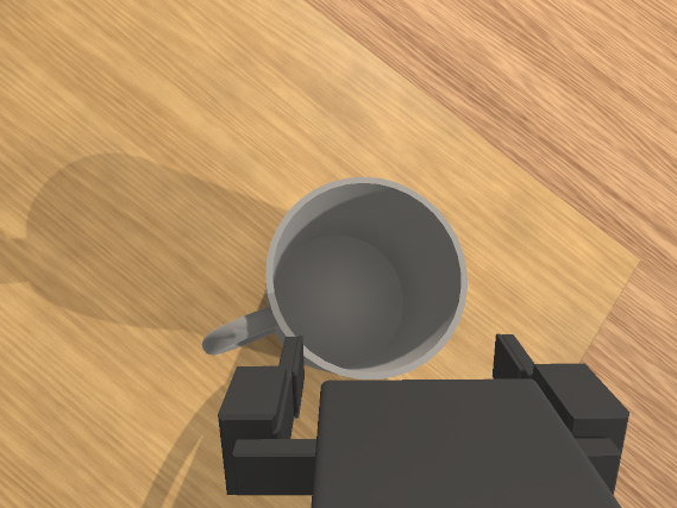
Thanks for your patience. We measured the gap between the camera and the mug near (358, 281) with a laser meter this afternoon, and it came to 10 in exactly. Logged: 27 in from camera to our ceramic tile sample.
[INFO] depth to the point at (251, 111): 10.6 in
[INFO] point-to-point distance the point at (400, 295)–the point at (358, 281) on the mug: 0.9 in
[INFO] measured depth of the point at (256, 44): 11 in
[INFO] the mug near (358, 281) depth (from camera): 10 in
